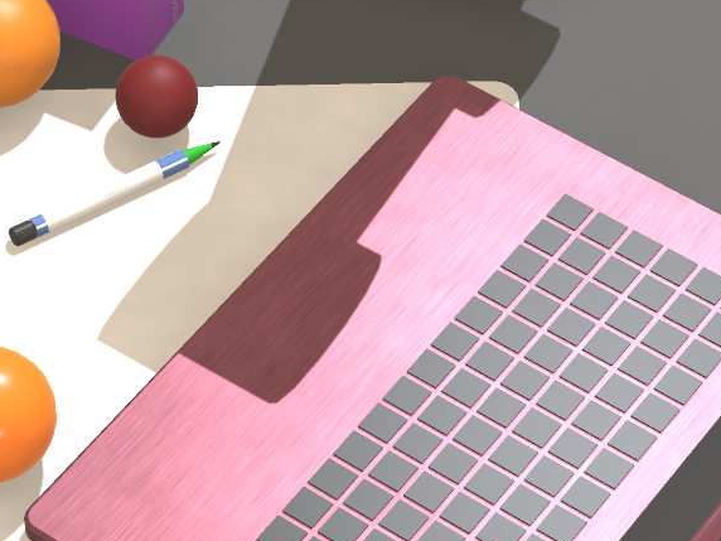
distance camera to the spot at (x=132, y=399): 1.52 m
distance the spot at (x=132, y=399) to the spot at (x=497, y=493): 0.17 m
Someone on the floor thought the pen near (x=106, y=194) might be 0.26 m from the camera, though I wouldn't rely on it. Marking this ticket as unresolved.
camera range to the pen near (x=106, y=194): 1.6 m
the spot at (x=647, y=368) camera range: 1.53 m
